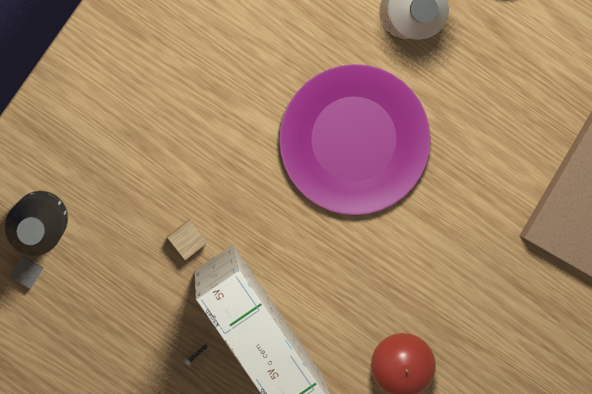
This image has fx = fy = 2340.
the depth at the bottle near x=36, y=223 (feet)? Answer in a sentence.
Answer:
The depth at the bottle near x=36, y=223 is 8.5 feet.
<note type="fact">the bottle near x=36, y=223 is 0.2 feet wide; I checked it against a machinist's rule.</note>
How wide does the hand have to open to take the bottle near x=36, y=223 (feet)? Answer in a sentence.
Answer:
Edge to edge, the bottle near x=36, y=223 spans 0.2 feet.
